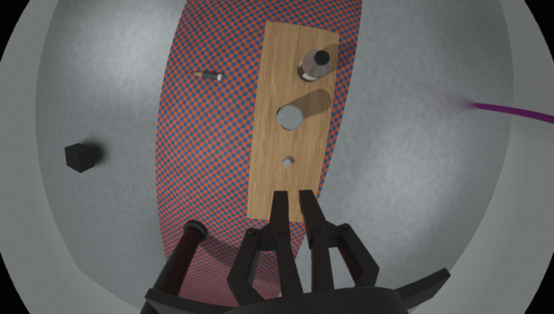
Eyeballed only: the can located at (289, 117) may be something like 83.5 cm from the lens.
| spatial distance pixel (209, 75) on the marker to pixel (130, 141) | 144.8 cm |
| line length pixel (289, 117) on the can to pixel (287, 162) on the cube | 17.2 cm |
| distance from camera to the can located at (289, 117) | 35.8 cm |
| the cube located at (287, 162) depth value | 50.2 cm |
